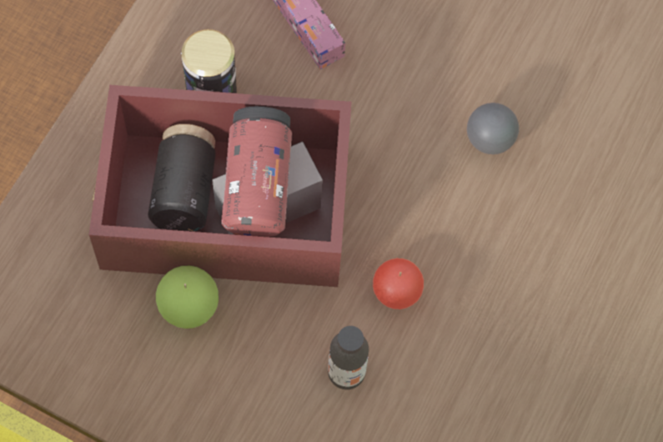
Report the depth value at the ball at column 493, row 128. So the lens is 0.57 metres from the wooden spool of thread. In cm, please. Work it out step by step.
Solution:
Physical size ≈ 6.5 cm
Endpoints: (467, 128), (519, 128)
Size in the image = 519 − 467 = 52 px
Focal length ≈ 1570 px
Depth = focal length × physical size ÷ size in the image = 1570 × 6.5 ÷ 52 = 196.2 cm
